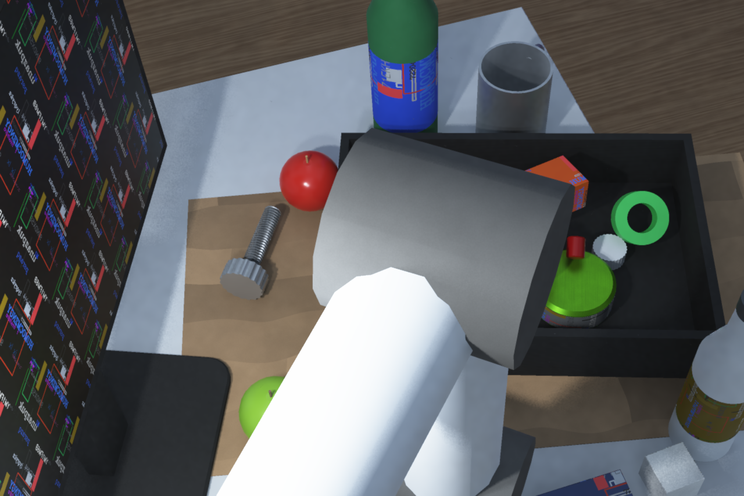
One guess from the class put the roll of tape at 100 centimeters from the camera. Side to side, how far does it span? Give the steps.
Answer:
Distance from the camera ≈ 110.1 cm
Edges: (611, 218), (668, 218)
Size in pixels = 668 - 611 = 57 px
Focal length ≈ 1040 px
Real size = distance from the camera × size in pixels / focal length = 110.1 × 57 / 1040 = 6.0 cm
